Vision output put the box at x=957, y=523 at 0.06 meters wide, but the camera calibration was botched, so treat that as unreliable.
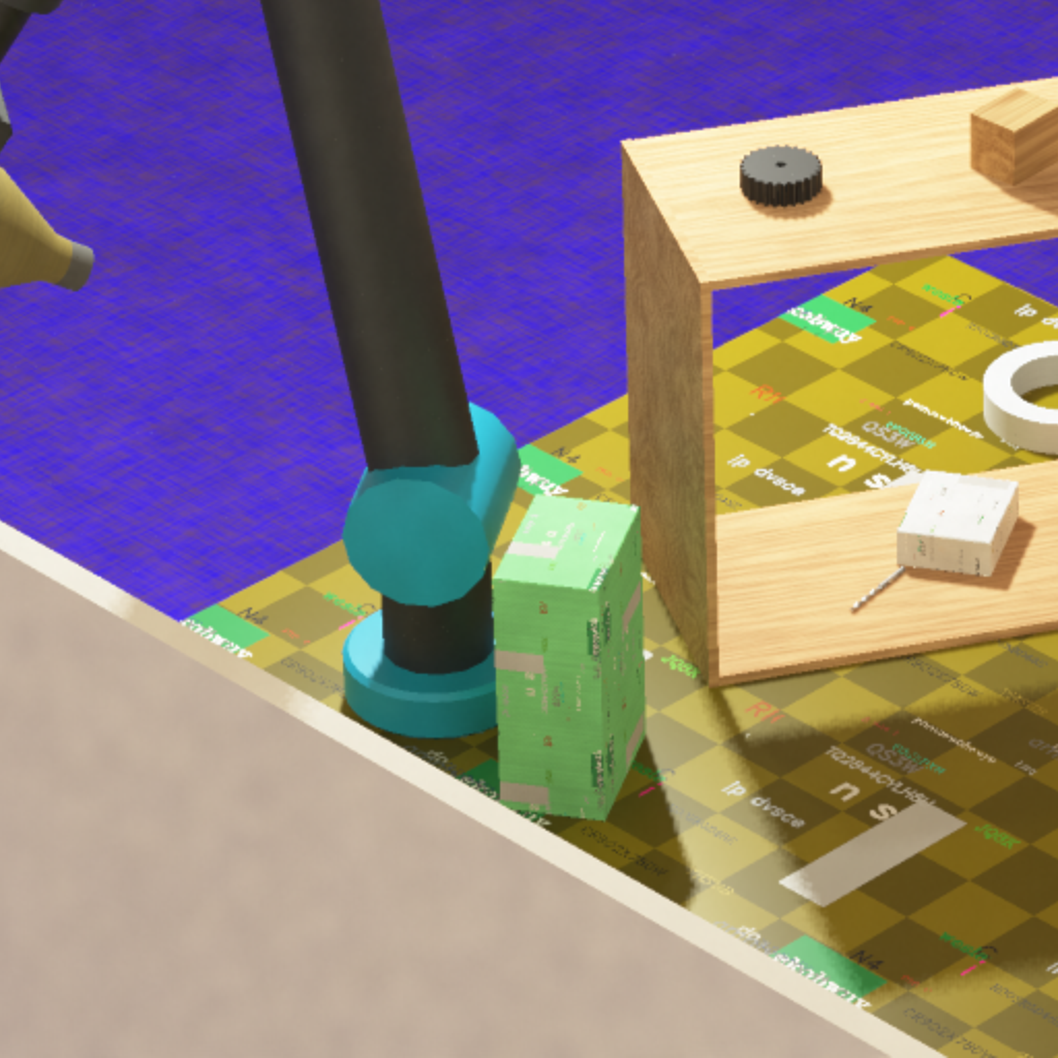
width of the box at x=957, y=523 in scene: 0.07 meters
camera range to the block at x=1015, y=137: 4.88 meters
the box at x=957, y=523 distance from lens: 5.05 meters
